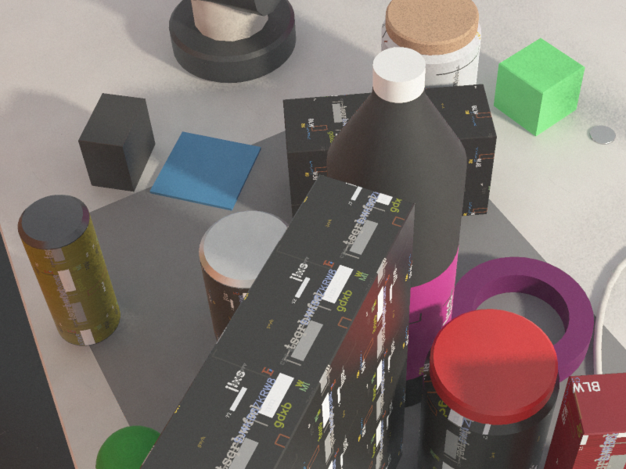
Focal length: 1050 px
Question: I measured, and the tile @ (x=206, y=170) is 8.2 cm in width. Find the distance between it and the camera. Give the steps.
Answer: Actual size = 8.2 cm (as stated)
Endpoints: (166, 161), (246, 178)
Size in the image = √((246 − 166)² + (178 − 161)²) = 82 px
Depth = focal length × actual size / size in the image = 1050 × 8.2 / 82 = 105.0 cm
